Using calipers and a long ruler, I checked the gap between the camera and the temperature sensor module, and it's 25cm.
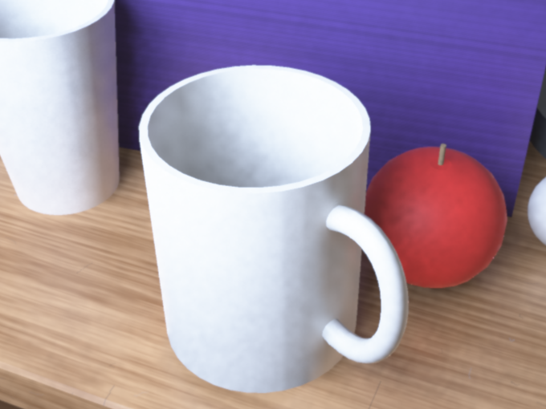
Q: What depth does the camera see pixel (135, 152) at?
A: ~49.1cm
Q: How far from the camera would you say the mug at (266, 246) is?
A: ~29.8cm
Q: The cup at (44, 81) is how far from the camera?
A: ~38.6cm
